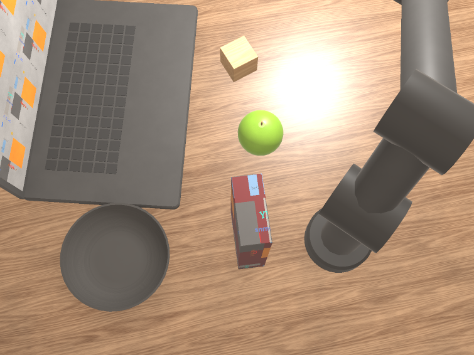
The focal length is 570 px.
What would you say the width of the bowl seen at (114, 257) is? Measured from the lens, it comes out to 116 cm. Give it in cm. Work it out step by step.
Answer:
Depth ≈ 116.0 cm (from the question)
Edge pixels: (67, 233), (162, 281)
Apparent span = √((162 - 67)² + (281 - 233)²) = 106 px
Actual span = depth × apparent span / focal length = 116.0 × 106 / 570 = 21.6 cm
